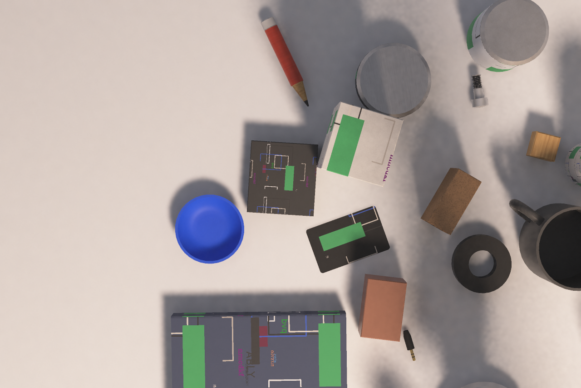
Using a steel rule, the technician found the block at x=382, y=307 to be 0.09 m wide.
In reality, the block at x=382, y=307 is 0.09 m wide.
